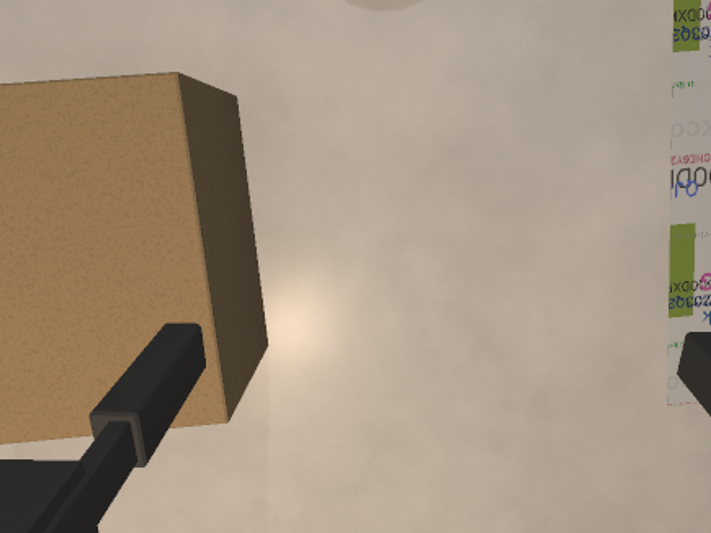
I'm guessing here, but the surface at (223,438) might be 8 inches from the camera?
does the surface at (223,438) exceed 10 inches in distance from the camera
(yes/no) yes
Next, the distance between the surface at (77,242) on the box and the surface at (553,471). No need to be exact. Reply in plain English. My estimate is 10 inches.
